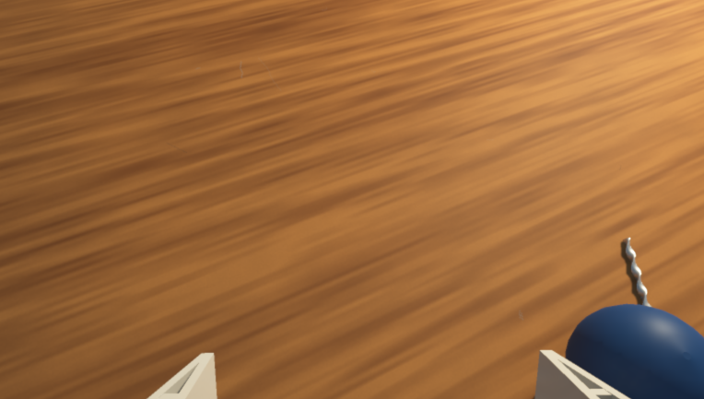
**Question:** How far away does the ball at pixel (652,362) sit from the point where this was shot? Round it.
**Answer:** 12 centimeters

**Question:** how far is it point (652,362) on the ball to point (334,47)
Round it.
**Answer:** 22 centimeters

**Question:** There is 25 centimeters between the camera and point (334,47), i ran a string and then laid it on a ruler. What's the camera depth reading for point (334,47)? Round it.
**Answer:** 25 centimeters

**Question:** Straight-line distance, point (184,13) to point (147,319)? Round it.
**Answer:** 19 centimeters

